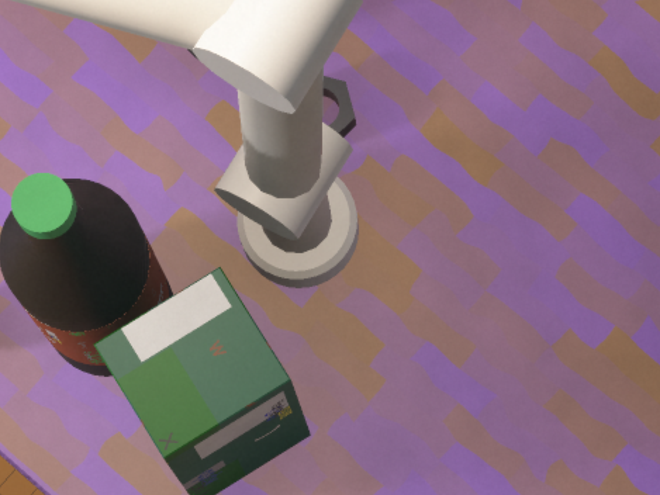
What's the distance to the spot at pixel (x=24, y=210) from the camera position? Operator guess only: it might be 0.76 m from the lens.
roughly 1.59 m
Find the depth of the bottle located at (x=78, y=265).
roughly 1.66 m
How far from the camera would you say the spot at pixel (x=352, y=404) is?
roughly 1.87 m
